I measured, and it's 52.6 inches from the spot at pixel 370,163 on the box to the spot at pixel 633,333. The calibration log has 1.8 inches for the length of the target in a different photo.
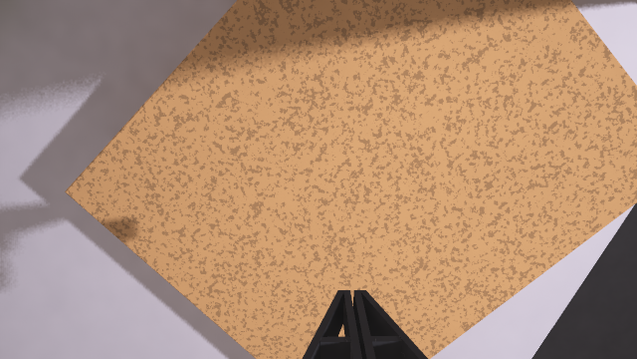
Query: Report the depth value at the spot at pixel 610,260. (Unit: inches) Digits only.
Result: 42.8
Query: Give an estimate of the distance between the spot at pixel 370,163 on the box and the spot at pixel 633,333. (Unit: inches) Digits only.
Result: 52.6
